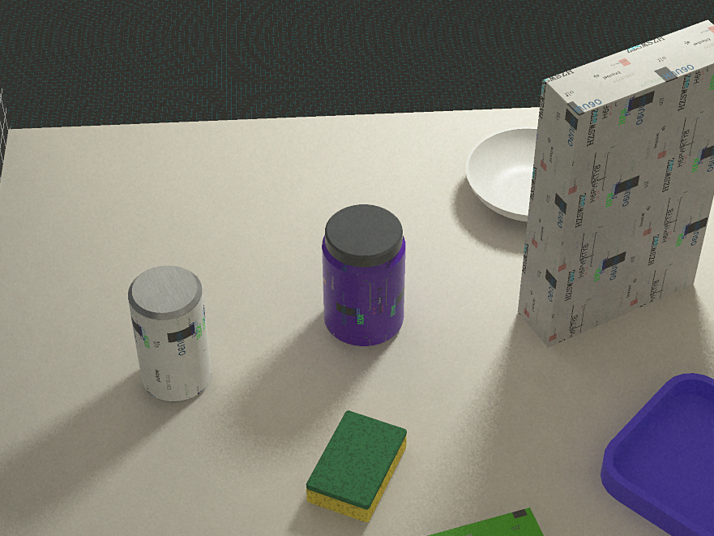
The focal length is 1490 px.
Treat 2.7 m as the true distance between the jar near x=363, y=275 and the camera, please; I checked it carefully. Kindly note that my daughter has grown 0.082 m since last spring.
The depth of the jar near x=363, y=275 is 2.7 m.
